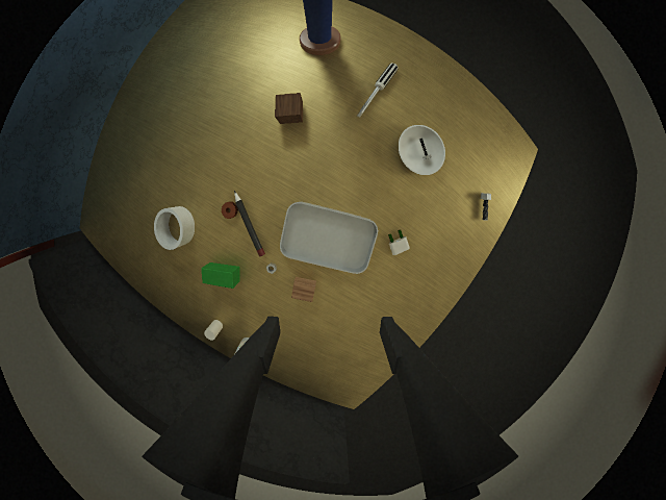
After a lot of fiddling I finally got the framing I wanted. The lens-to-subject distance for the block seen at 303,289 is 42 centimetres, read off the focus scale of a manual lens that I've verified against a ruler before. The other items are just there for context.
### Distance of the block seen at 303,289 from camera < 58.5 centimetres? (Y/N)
Y.

